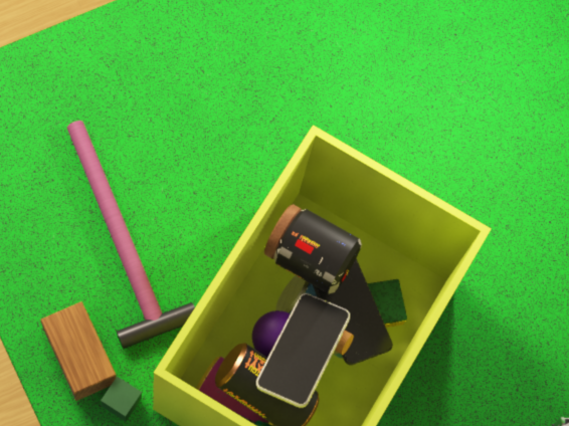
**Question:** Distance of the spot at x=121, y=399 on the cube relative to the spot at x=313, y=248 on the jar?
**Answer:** 1.1 ft

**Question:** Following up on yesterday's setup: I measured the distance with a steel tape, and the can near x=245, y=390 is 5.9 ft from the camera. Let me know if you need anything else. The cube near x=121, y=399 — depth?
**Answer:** 6.2 ft

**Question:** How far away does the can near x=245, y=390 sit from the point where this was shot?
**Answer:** 5.9 ft

